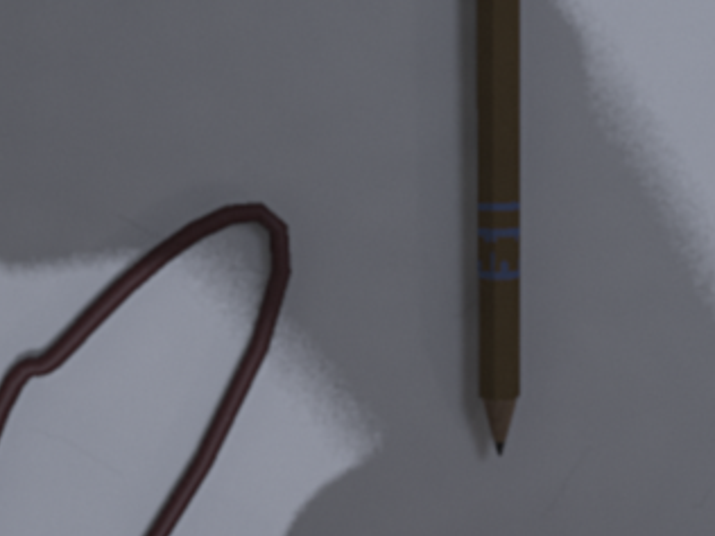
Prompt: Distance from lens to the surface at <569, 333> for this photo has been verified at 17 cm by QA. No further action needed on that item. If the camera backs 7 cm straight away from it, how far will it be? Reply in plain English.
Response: That would be 24 cm.

